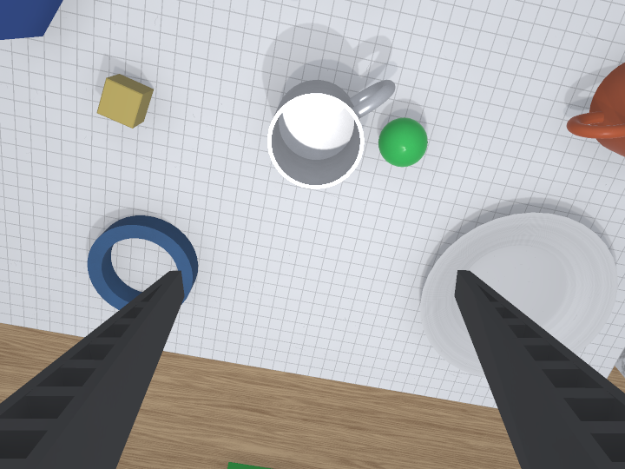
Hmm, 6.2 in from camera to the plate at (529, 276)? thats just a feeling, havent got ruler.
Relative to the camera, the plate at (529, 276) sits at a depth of 19.9 in.
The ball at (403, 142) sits 16.2 in from the camera.
